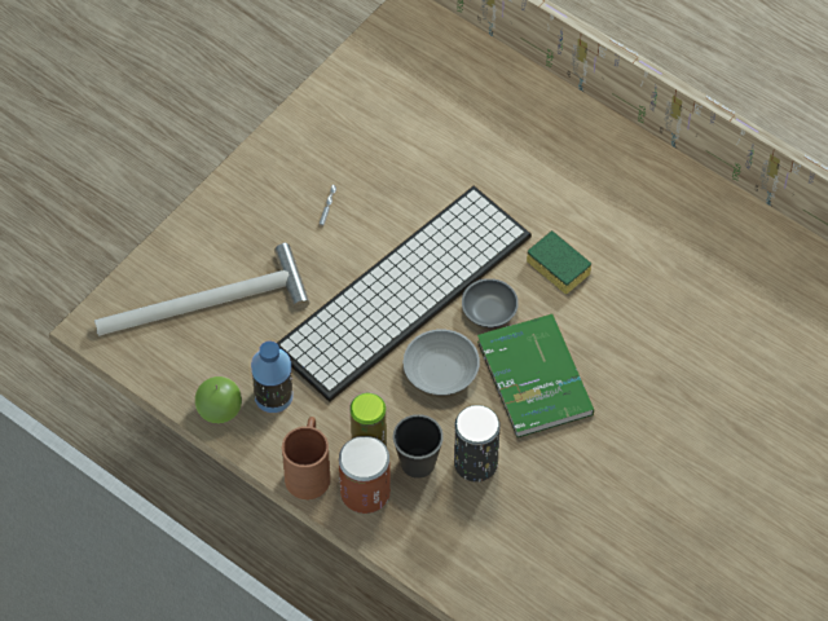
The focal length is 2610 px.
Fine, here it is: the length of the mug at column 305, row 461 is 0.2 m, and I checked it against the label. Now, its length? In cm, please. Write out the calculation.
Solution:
Physical size ~ 20.0 cm (from the question)
No estimate is needed, so the answer is 20.0 cm.
